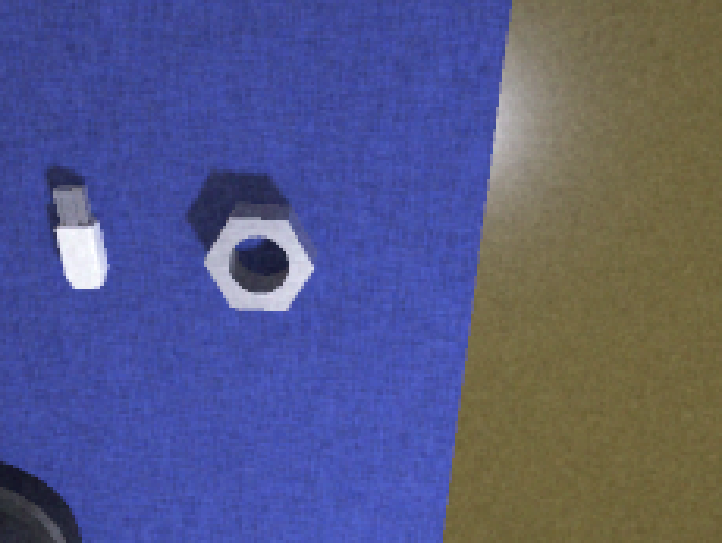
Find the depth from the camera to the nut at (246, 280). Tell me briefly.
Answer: About 35.4 centimeters from the camera.
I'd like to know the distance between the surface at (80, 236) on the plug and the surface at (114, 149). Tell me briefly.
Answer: Straight line: 3.8 centimeters.
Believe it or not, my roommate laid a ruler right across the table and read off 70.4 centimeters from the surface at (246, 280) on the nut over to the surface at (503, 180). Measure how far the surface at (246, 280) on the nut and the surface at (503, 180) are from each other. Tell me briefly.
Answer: 70.4 centimeters, as you mentioned.
